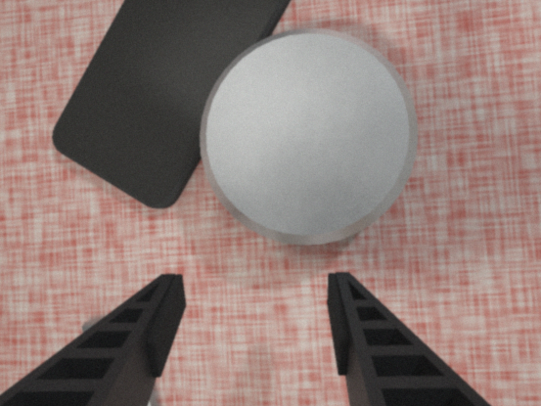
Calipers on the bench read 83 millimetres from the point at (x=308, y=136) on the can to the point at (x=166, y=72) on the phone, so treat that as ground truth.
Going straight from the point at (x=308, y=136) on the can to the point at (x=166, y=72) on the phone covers 83 millimetres.
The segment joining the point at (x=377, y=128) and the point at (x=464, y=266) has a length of 76 millimetres.
